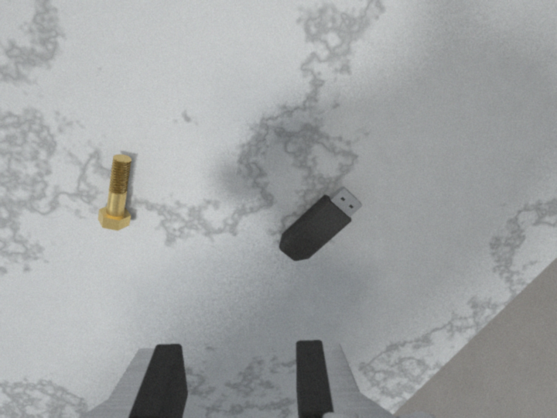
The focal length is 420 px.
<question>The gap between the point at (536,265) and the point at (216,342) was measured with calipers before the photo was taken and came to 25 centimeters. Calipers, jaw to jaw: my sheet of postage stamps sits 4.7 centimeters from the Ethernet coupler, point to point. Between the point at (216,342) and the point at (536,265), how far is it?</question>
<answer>25 centimeters</answer>
